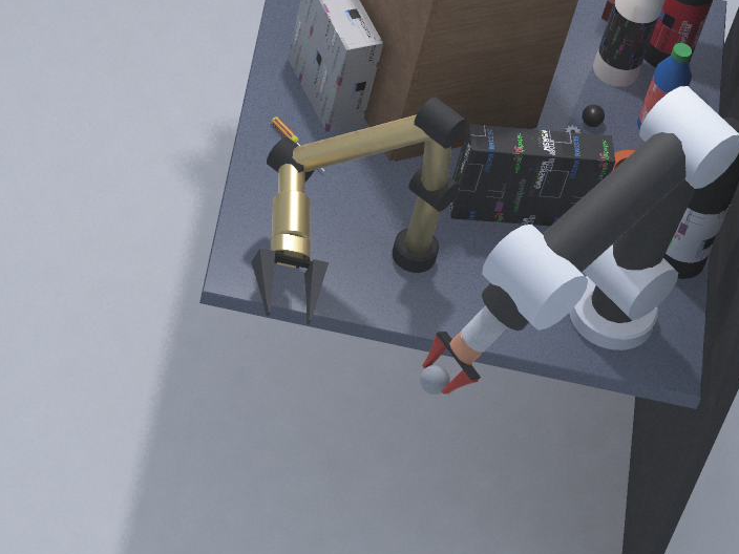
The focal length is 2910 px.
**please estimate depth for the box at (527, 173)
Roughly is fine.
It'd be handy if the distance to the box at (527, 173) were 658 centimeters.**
447 centimeters

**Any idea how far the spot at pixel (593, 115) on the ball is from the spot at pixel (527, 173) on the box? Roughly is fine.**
28 centimeters

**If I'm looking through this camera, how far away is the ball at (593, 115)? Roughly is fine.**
470 centimeters

